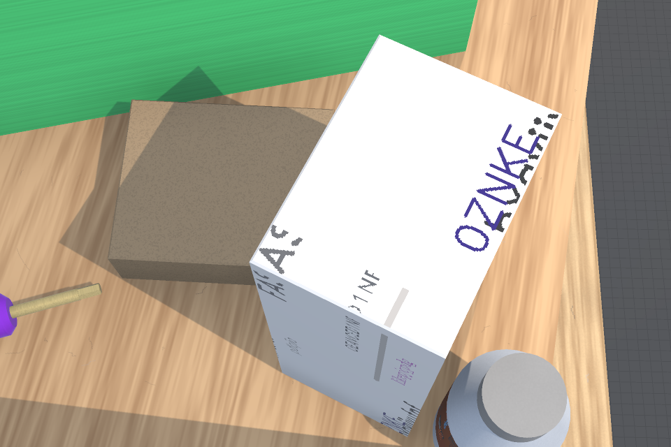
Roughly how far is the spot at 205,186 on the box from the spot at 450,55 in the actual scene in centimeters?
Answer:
15.3 cm
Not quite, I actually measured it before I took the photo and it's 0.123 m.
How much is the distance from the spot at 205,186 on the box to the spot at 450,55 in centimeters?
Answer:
12.3 cm
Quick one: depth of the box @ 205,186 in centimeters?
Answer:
34.8 cm
